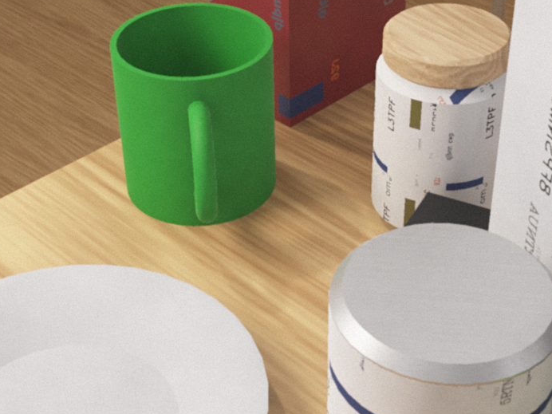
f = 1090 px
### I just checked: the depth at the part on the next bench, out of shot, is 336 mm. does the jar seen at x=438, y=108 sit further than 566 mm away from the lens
No

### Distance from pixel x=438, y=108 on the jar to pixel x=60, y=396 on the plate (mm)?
About 204 mm

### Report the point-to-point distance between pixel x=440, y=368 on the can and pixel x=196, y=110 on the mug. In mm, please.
About 217 mm

